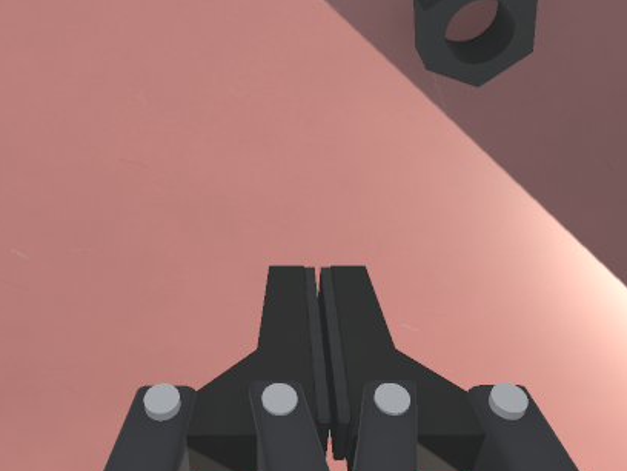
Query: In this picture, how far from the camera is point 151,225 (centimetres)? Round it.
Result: About 15 centimetres
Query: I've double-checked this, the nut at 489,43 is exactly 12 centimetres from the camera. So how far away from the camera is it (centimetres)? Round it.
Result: 12 centimetres
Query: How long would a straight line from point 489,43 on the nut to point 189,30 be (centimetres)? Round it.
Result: About 6 centimetres
